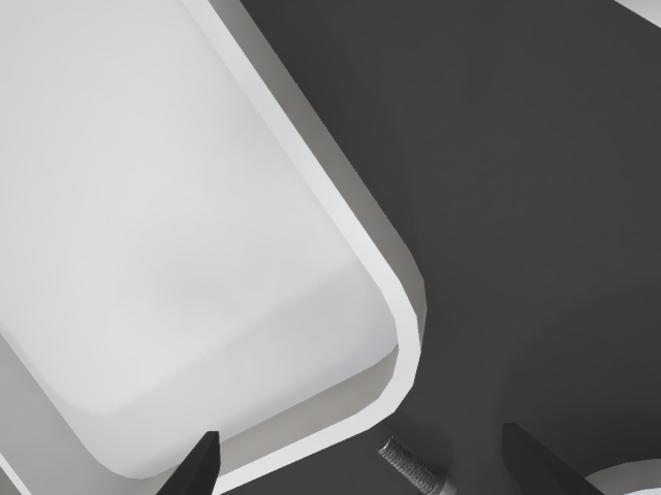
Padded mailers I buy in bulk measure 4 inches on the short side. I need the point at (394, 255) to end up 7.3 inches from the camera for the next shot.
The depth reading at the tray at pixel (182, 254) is 7.9 inches.
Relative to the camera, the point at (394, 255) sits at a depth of 5.9 inches.
